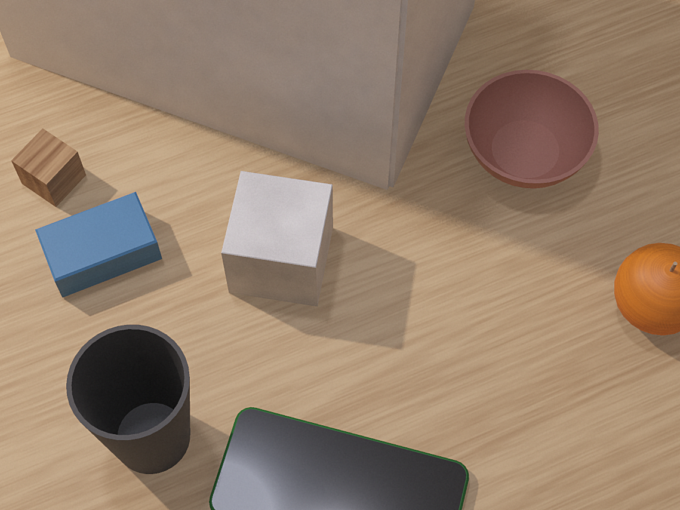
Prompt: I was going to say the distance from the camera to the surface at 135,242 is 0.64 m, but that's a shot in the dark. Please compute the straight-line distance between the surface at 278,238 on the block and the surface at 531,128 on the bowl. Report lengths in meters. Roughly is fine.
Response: 0.22 m.

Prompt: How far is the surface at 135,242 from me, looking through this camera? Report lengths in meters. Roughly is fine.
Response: 0.84 m.

